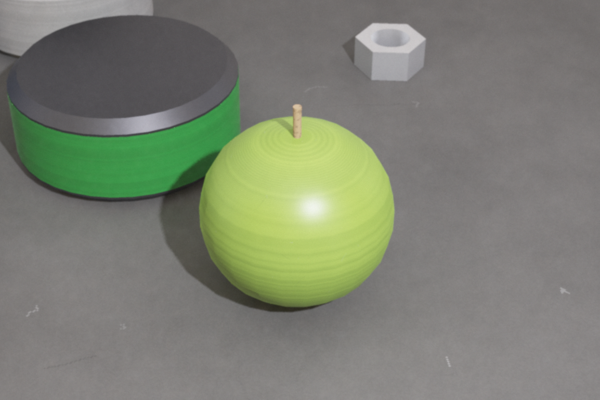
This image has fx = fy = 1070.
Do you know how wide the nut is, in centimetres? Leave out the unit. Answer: 2.9
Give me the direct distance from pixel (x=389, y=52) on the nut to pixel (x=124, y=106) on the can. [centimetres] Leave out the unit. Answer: 12.7
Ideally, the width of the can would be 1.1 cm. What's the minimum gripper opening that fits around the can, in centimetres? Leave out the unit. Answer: 8.1
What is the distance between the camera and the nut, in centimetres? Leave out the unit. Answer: 44
